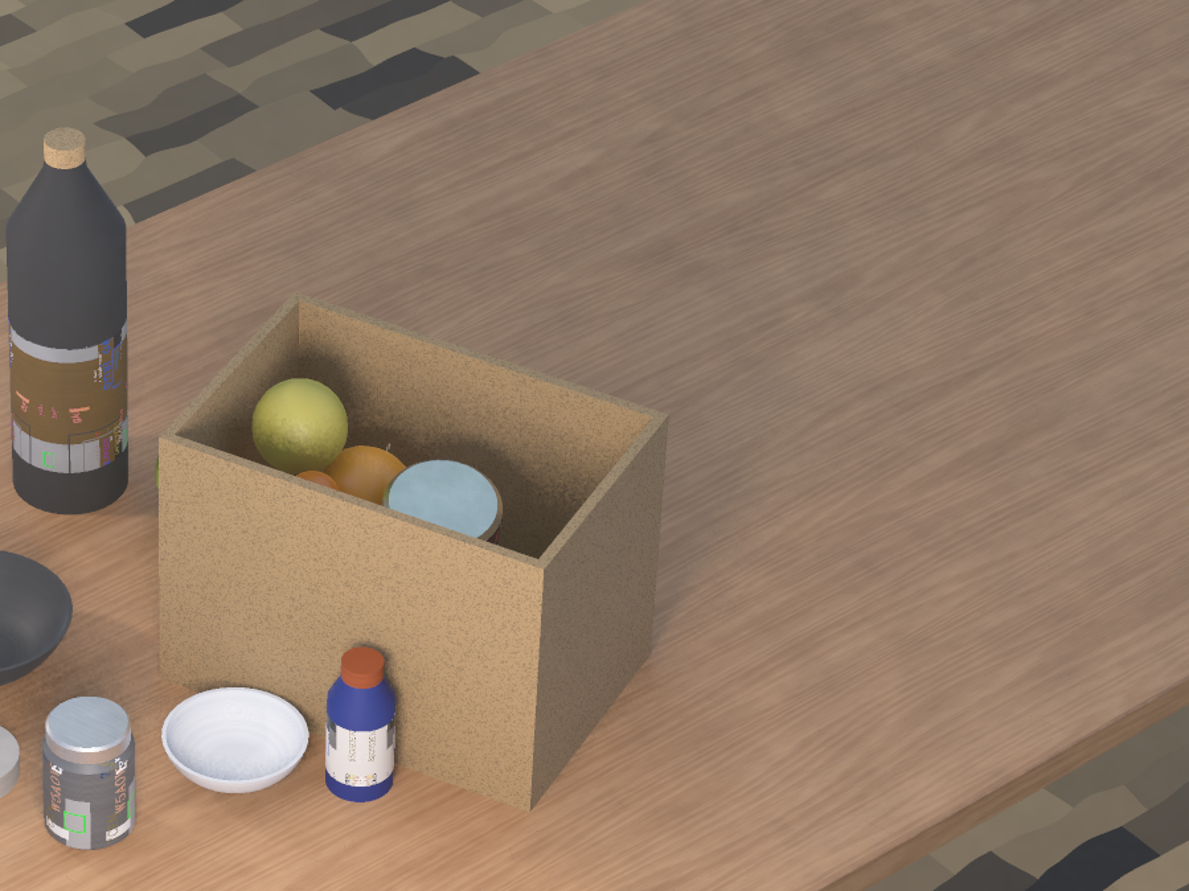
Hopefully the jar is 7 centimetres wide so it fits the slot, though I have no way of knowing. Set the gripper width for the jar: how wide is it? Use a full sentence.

In reality, the jar is 6 centimetres wide.

